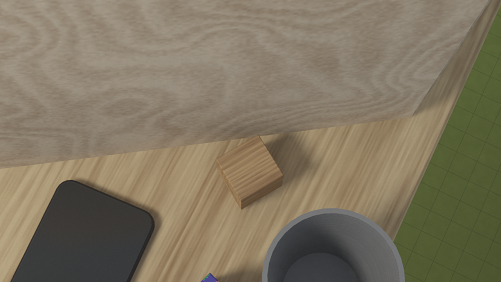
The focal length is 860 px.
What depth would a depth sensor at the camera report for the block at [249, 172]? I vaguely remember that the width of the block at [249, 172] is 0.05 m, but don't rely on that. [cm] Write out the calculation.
Real size ≈ 3.5 cm
Edge pixels: (226, 185), (272, 158)
Apparent size = √((272 − 226)² + (185 − 158)²) = 53 px
Depth = focal length × real size ÷ apparent size = 860 × 3.5 ÷ 53 = 56.8 cm
